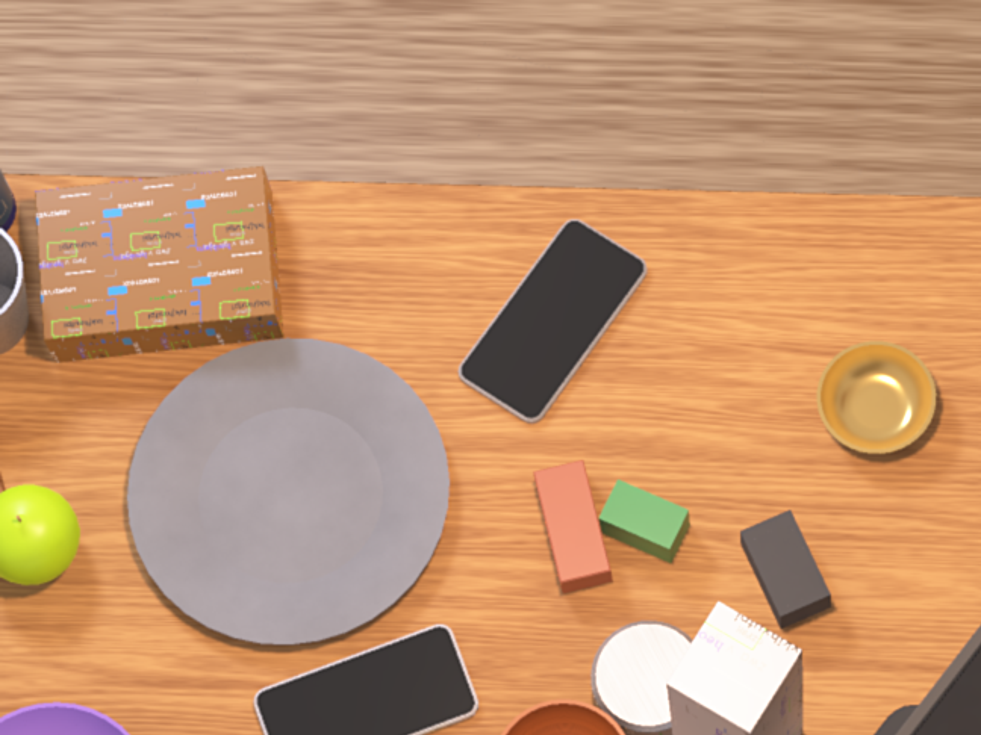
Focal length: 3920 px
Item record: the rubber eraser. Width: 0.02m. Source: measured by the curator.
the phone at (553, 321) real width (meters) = 0.08
